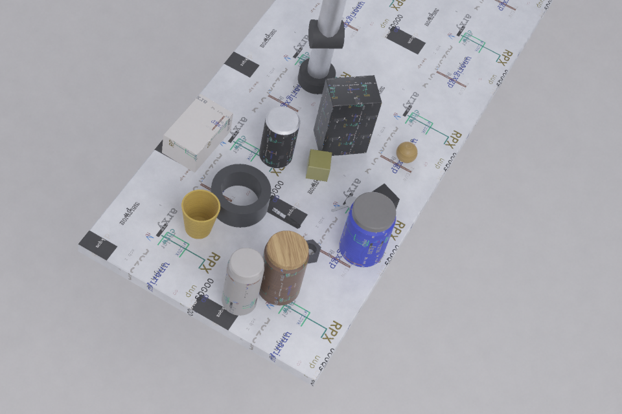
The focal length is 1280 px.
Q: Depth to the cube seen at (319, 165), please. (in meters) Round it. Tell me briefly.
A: Around 2.5 m.
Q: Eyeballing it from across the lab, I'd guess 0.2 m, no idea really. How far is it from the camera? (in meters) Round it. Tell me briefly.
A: Around 2.5 m.
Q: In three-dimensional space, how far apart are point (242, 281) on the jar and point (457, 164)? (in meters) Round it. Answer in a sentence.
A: My estimate is 1.3 m.
